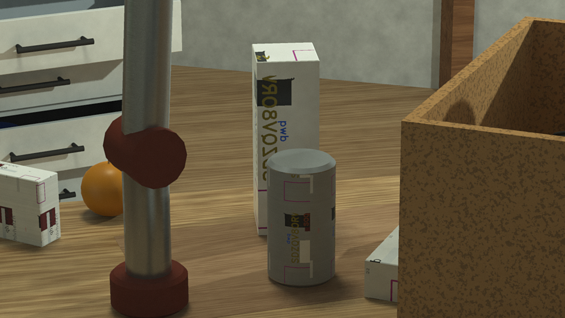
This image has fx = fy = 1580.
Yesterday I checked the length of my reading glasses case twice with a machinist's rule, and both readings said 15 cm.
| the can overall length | 13 cm |
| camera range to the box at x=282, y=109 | 160 cm |
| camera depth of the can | 149 cm |
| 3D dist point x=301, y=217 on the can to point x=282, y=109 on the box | 15 cm |
